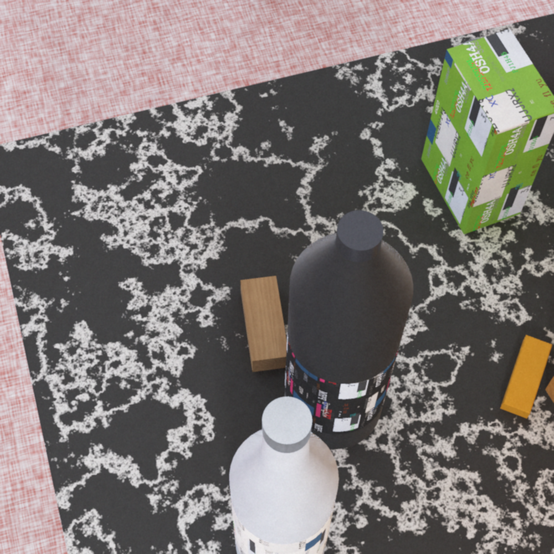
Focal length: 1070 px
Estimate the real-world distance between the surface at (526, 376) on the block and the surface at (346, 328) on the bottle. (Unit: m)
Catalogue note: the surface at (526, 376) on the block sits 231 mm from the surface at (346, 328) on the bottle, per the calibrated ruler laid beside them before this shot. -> 0.231m
